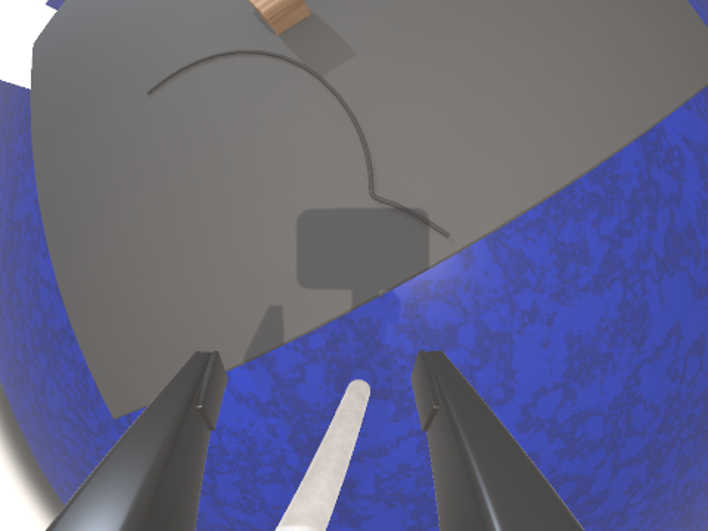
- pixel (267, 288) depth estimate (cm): 24.5
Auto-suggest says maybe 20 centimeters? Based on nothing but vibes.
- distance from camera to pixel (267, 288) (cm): 24.5
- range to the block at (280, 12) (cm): 20.6
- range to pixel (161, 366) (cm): 27
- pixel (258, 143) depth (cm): 24
